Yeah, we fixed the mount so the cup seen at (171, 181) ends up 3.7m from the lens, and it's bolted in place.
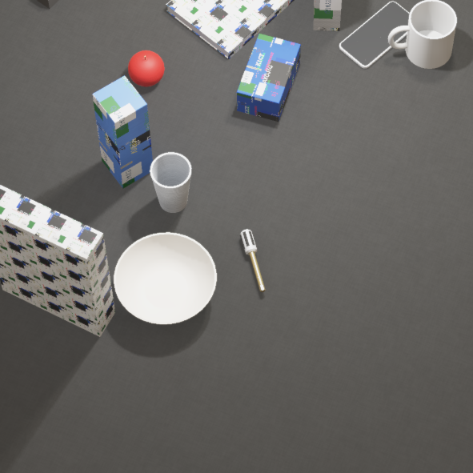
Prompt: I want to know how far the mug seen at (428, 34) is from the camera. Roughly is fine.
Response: about 3.9m

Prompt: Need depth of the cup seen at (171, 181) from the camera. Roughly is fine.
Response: 3.7m

